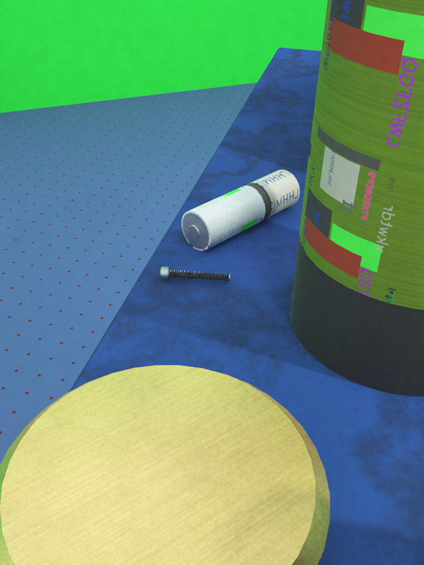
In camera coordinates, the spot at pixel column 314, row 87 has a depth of 51.5 cm.
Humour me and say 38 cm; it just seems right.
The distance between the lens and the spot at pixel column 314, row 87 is 51.5 cm.
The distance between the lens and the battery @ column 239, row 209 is 29.7 cm.
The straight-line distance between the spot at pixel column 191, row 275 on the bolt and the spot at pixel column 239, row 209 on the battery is 4.7 cm.
